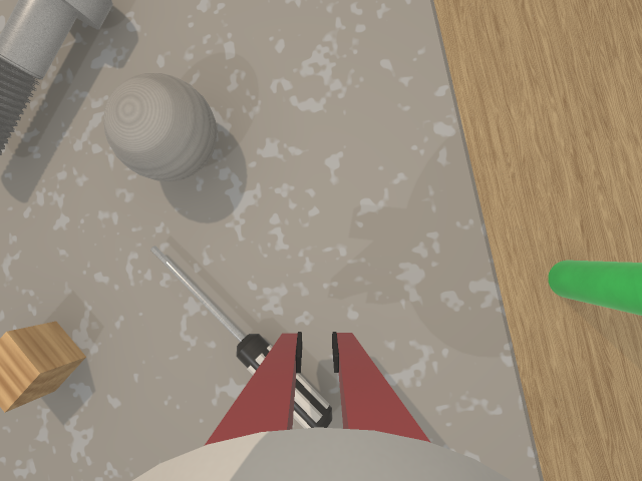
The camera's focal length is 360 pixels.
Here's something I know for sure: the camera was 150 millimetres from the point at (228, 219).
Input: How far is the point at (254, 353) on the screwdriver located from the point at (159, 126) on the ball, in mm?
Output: 86 millimetres
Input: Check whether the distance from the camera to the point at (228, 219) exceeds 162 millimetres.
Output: no
